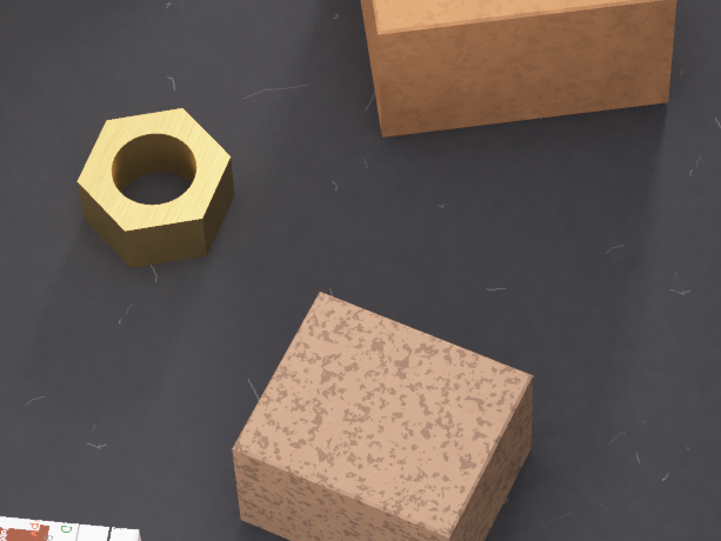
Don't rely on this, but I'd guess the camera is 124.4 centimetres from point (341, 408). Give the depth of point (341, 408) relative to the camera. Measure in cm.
About 92.5 centimetres.

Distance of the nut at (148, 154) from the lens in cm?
About 100.8 centimetres.

